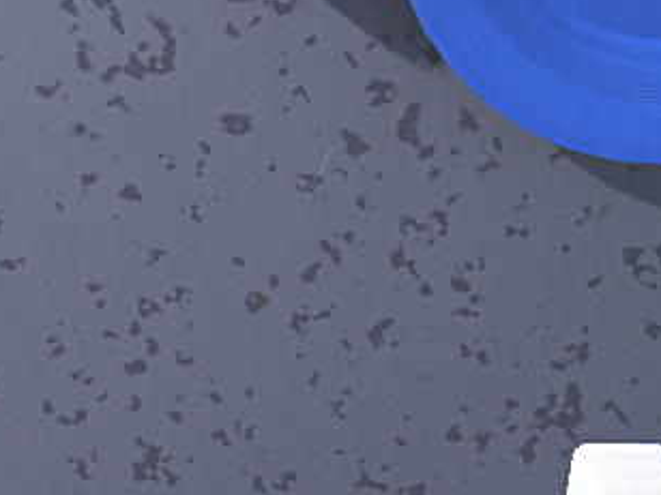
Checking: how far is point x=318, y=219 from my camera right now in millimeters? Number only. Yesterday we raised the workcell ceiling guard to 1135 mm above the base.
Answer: 354
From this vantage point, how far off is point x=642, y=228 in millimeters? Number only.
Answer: 346
